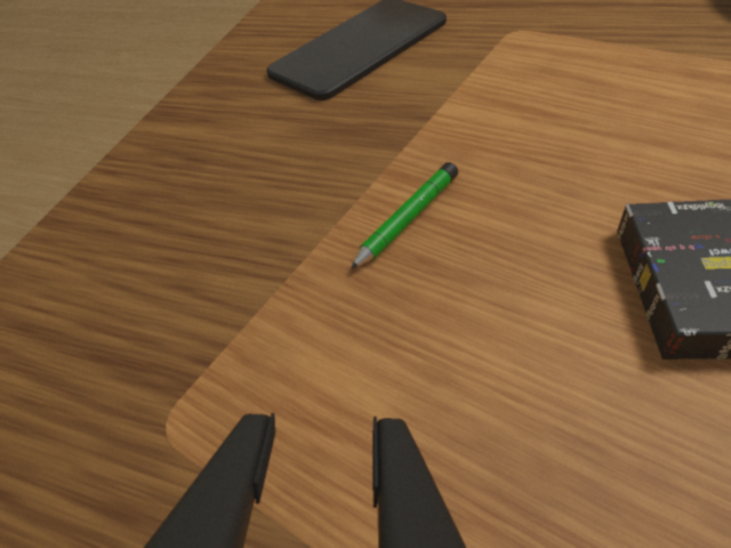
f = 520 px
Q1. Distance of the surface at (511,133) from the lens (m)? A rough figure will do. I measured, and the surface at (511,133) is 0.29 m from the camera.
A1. 0.29 m

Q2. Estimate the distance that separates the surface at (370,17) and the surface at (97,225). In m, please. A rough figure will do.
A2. 0.25 m

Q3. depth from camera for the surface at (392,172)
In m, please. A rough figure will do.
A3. 0.28 m

